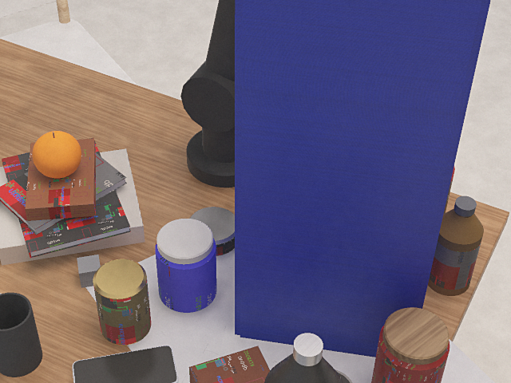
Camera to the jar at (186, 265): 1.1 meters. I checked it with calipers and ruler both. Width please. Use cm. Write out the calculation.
Distance from the camera ≈ 110.0 cm (from the question)
Edge pixels: (157, 266), (216, 265)
Size in pixels = √((216 − 157)² + (266 − 265)²) = 59 px
Focal length ≈ 900 px
Physical size = distance from the camera × size in pixels / focal length = 110.0 × 59 / 900 = 7.2 cm
